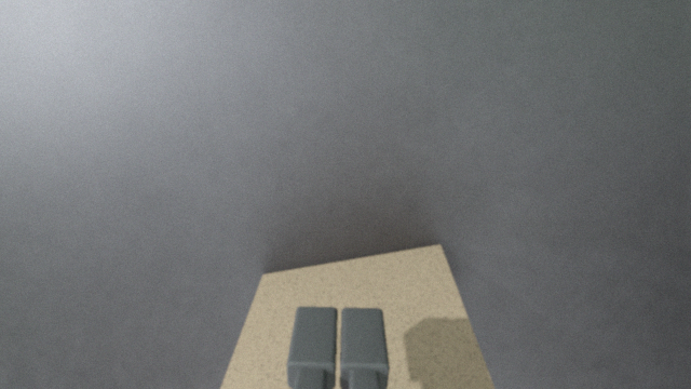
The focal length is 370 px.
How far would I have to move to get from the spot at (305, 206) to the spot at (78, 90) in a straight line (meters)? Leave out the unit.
0.105

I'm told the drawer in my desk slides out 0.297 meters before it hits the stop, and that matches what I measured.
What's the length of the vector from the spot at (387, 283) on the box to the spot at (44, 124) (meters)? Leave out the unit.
0.162

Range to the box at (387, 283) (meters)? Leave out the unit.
0.159

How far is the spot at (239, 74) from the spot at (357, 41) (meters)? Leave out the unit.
0.049

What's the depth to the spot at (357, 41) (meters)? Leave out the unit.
0.14

